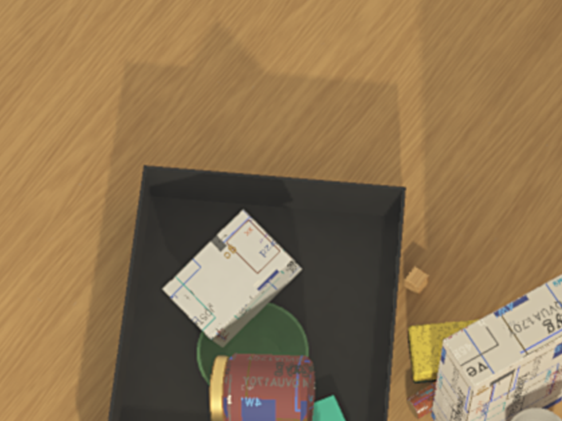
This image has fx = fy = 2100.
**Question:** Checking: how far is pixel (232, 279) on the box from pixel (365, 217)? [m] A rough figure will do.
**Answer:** 0.2

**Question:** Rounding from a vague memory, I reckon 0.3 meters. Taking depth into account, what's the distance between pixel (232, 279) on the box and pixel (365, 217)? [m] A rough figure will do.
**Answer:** 0.2

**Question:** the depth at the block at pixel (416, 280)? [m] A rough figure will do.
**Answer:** 2.4

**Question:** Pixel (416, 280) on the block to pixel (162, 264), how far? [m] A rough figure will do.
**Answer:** 0.3

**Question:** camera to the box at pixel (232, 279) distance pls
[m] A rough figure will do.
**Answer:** 2.3

